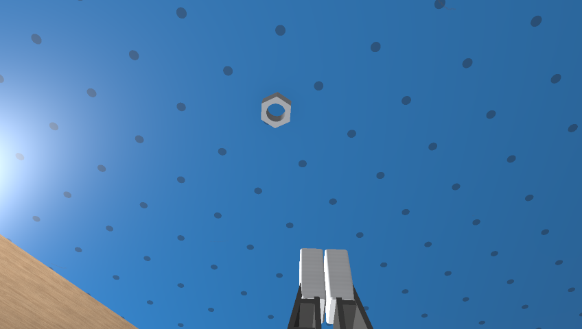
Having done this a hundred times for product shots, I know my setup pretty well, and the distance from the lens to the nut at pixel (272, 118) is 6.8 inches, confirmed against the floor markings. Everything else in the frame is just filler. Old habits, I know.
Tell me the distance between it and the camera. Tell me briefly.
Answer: That's 6.8 inches.
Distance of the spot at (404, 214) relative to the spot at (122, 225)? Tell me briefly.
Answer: 6.9 inches
